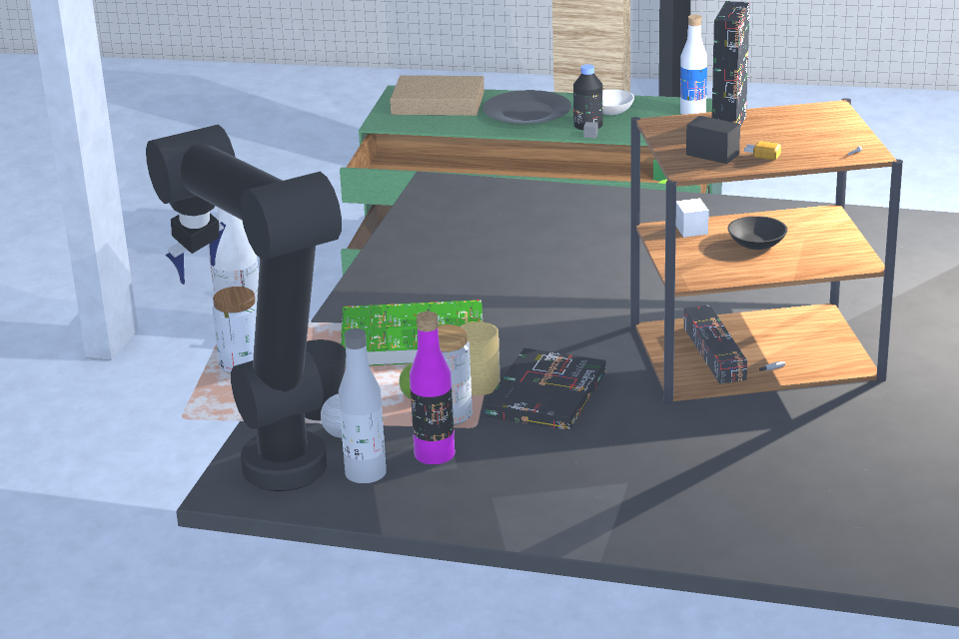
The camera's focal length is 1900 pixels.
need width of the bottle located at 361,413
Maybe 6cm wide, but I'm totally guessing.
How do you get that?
Distance ≈ 269.9 cm
Endpoints: (339, 407), (381, 404)
Apparent size = √((381 − 339)² + (407 − 404)²) = 42 px
True size = distance × apparent size / focal length = 269.9 × 42 / 1900 = 6.0 cm
